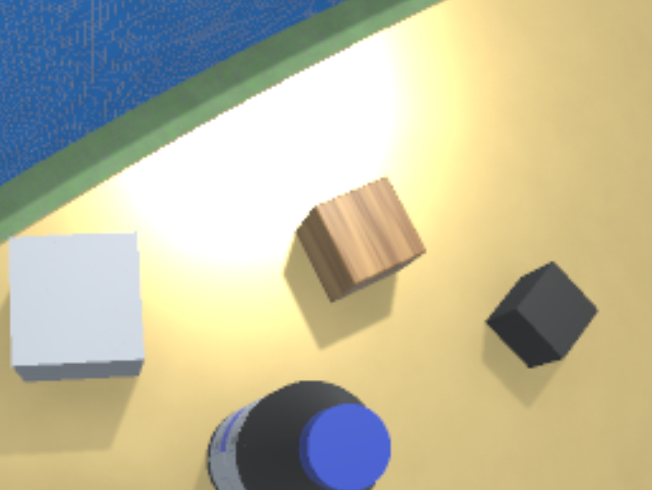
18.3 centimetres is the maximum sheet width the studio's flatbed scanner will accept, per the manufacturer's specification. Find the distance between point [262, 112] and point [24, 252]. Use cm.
17.6 centimeters
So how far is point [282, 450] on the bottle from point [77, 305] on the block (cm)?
12.9 centimeters
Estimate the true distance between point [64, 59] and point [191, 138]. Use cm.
61.9 centimeters
